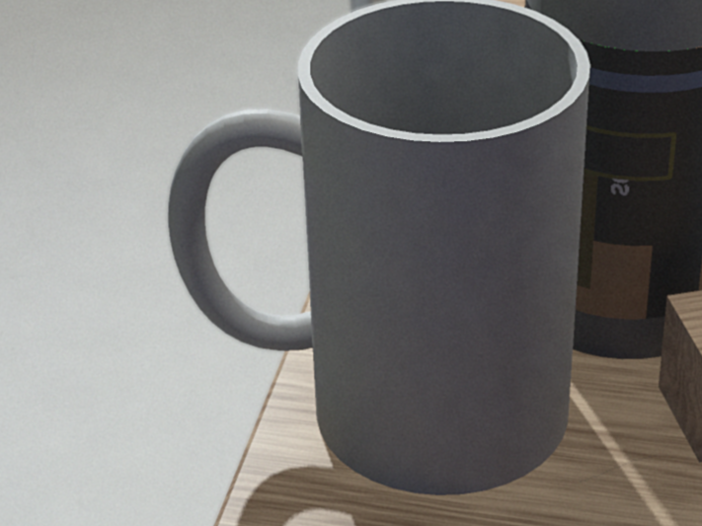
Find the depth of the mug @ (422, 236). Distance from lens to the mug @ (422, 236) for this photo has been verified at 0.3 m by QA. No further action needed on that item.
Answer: 0.3 m.
